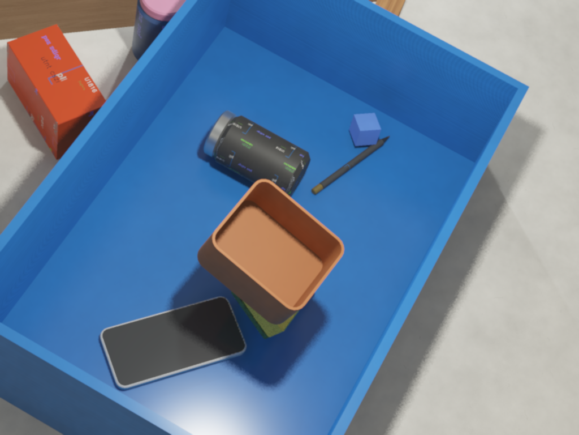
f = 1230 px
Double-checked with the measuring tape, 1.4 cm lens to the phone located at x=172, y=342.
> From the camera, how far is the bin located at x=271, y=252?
Roughly 1.38m.
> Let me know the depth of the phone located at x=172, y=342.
Roughly 1.4m. The 1.4 cm figure must have the wrong number or unit.
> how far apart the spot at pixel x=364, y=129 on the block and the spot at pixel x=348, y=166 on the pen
Roughly 0.05m.
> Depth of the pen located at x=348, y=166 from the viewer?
Roughly 1.57m.
